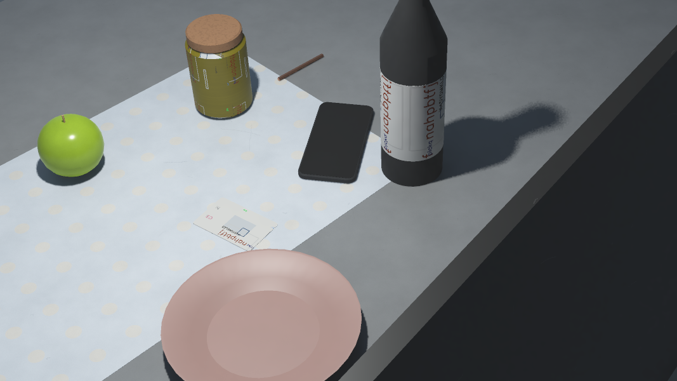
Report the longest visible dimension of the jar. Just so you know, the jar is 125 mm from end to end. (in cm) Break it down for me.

True span = 12.5 cm (as stated)
So the length is 12.5 cm.
